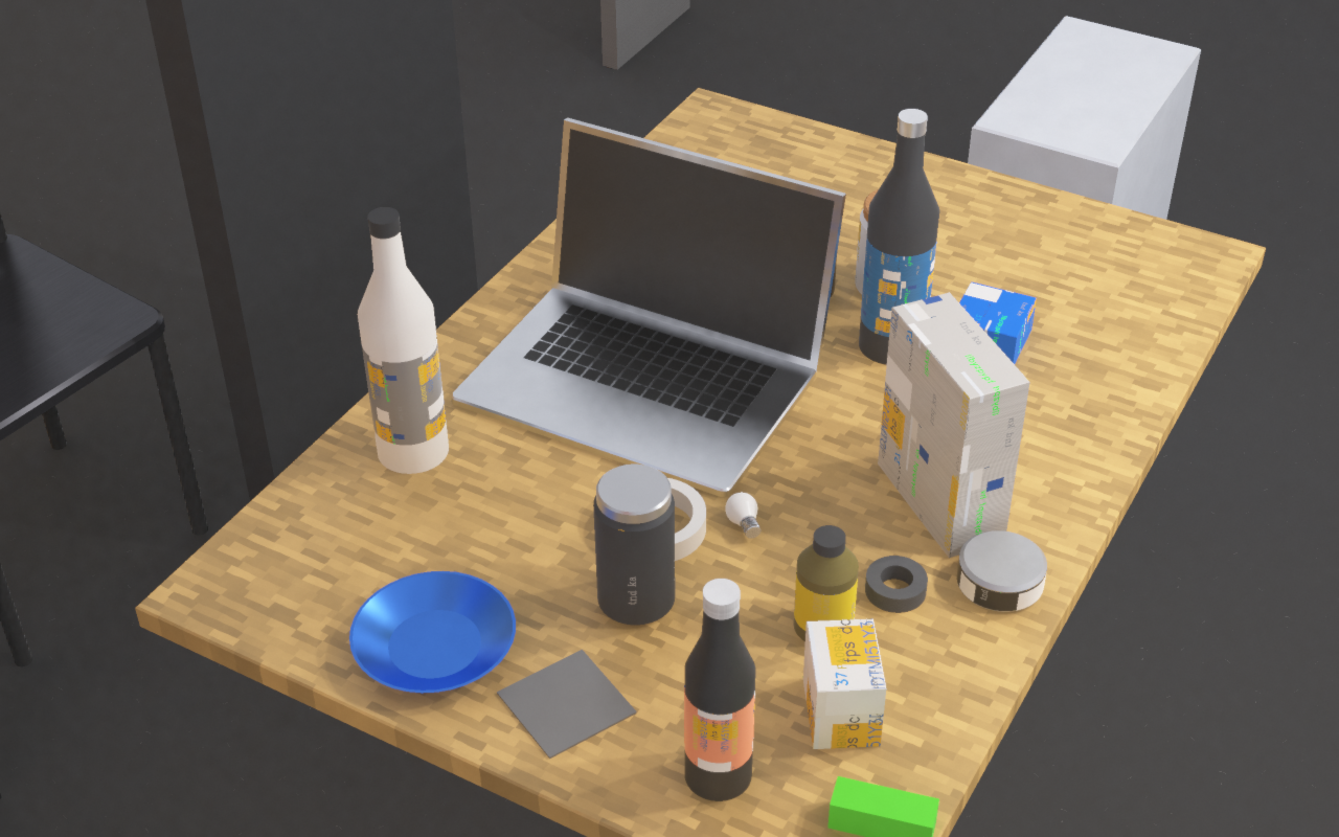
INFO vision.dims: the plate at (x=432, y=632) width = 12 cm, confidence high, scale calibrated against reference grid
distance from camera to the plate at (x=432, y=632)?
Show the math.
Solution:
Real size = 12.0 cm (from the question)
Endpoints: (350, 631), (515, 631)
Apparent size = 515 - 350 = 165 px
Focal length ~ 1840 px
Distance from the camera = focal length * real size / apparent size = 1840 * 12.0 / 165 = 133.8 cm
